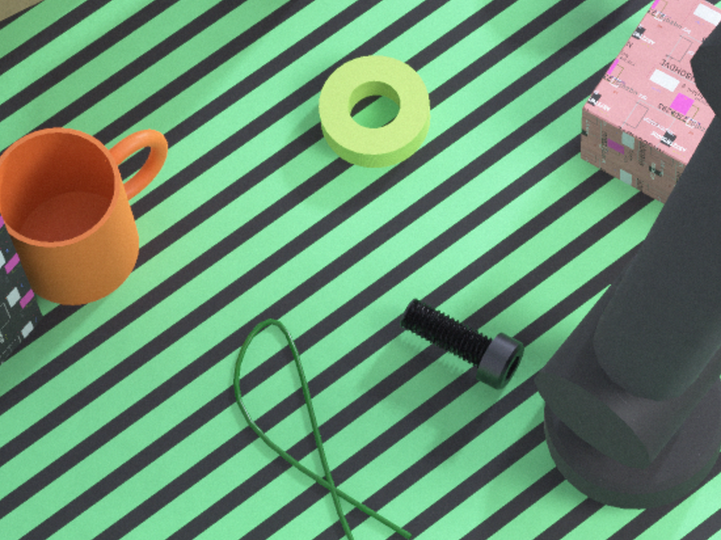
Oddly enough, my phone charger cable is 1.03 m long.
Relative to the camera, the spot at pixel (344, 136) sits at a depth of 1.76 m.
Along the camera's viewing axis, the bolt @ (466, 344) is 1.7 m out.
